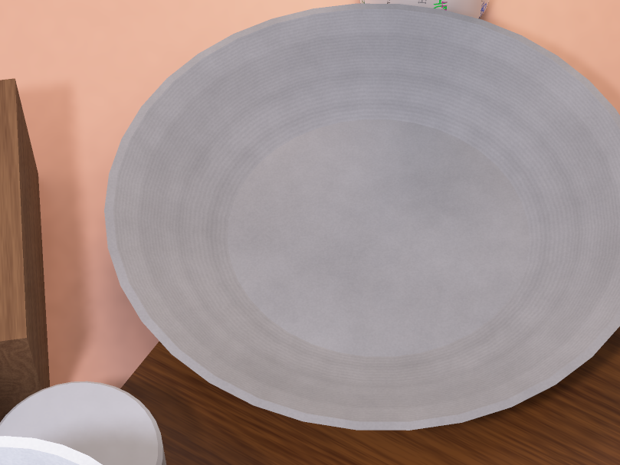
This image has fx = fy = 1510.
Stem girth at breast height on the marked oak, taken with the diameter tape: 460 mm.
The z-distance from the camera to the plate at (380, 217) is 533 mm.
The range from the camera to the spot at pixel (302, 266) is 519 mm.
